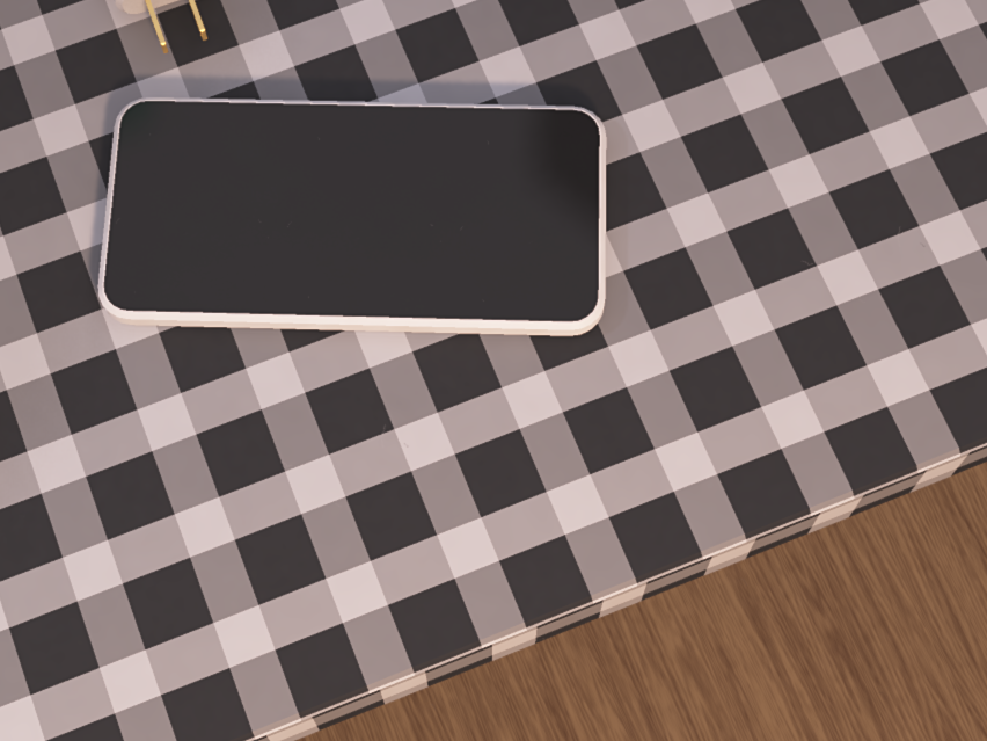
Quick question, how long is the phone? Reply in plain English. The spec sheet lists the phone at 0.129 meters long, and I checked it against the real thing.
0.129 meters, as you mentioned.
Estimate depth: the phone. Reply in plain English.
0.511 meters.
